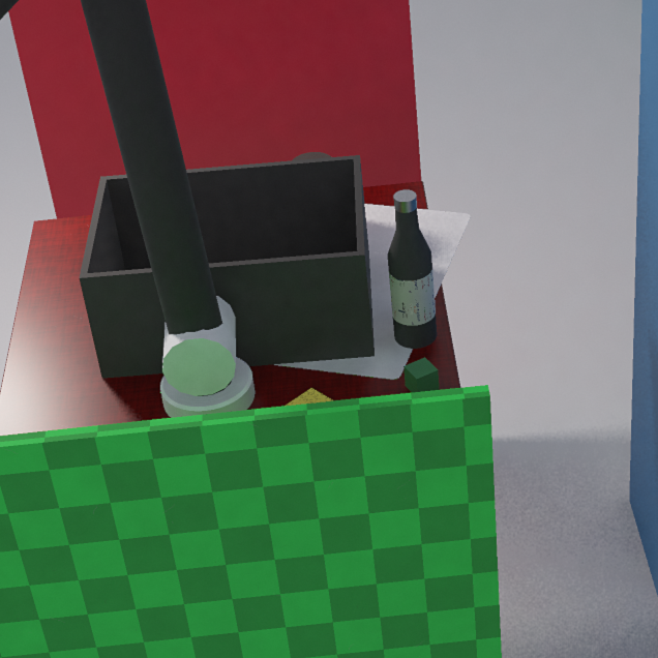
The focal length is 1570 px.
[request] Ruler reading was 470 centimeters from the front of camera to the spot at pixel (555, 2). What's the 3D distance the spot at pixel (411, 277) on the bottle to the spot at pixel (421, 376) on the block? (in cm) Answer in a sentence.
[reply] Between the spot at pixel (411, 277) on the bottle and the spot at pixel (421, 376) on the block, the distance is 13 centimeters.
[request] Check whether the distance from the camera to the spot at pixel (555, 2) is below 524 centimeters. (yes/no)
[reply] yes
